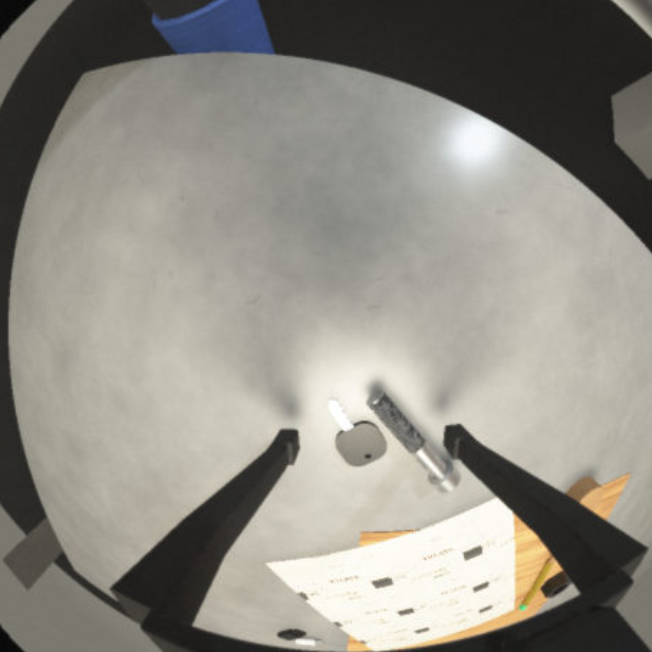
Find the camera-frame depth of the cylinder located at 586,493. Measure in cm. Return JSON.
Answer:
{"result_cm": 14}
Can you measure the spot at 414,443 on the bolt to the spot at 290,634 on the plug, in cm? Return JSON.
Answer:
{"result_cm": 33}
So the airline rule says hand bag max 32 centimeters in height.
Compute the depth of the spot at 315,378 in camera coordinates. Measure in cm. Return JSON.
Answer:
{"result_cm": 16}
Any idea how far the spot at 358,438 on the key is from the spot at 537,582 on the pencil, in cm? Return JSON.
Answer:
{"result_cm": 33}
